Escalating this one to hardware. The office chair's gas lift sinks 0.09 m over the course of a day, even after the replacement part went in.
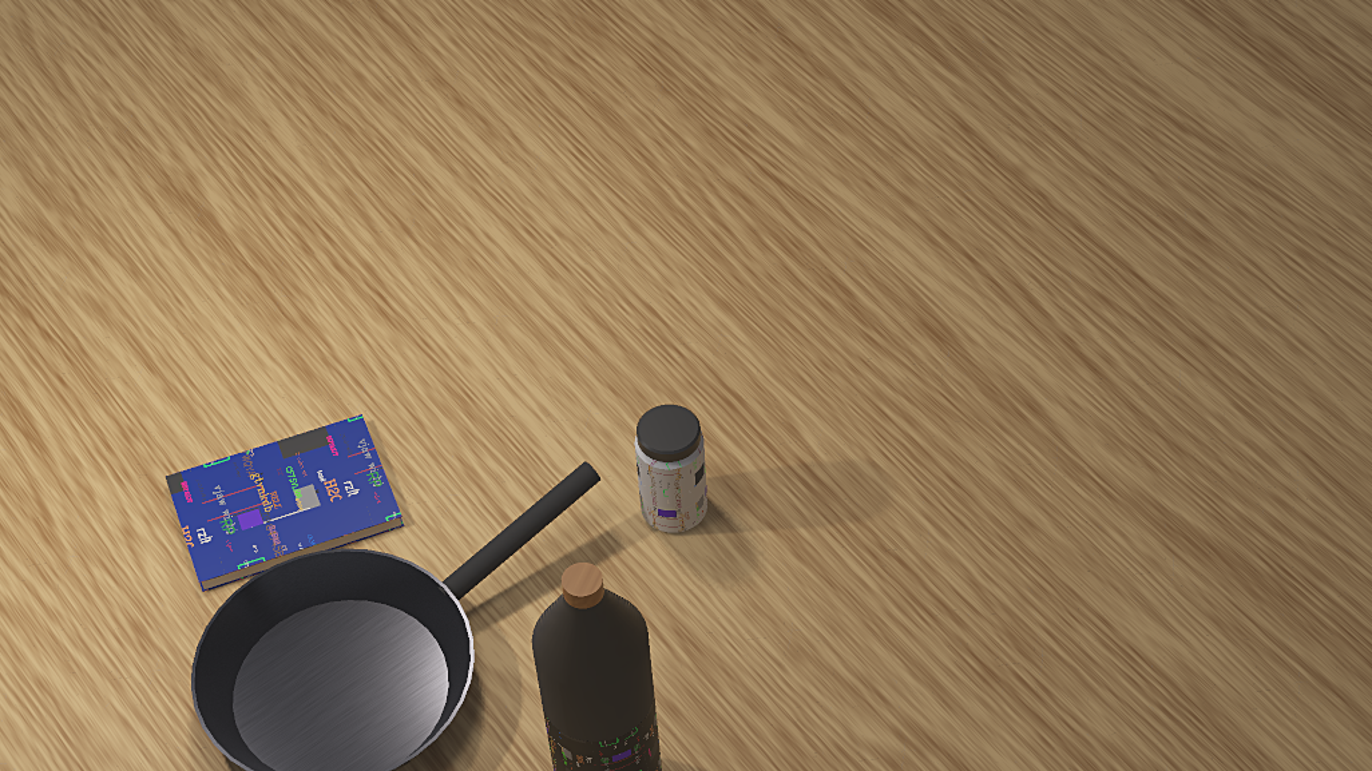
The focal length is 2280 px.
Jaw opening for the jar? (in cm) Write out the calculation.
Distance from the camera: about 197.9 cm
Opposite edges: (638, 470), (704, 466)
Apparent span = sqrt((704 - 638)^2 + (470 - 466)^2) = 66 px
True span = distance from the camera * apparent span / focal length = 197.9 * 66 / 2280 = 5.7 cm
